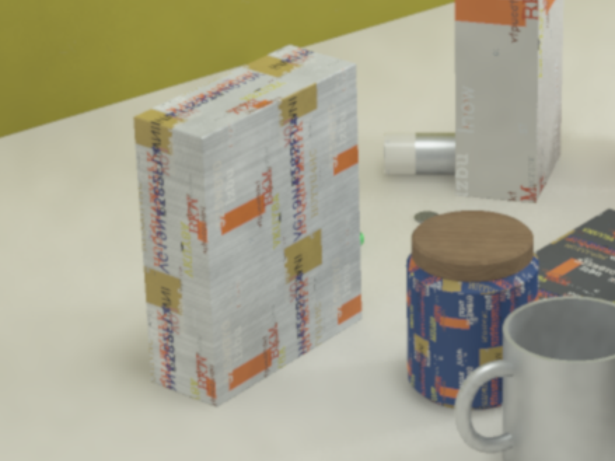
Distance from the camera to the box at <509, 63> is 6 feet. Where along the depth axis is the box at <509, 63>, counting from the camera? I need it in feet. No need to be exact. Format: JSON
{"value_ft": 6}
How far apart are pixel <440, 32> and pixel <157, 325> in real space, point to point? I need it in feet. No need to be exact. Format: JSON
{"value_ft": 2}
